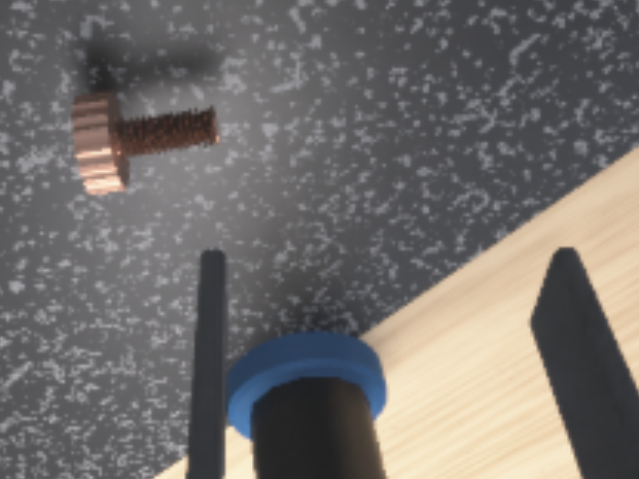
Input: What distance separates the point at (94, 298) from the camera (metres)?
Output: 0.388
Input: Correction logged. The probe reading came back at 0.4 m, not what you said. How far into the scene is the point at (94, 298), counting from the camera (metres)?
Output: 0.4
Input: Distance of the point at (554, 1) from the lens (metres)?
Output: 0.311
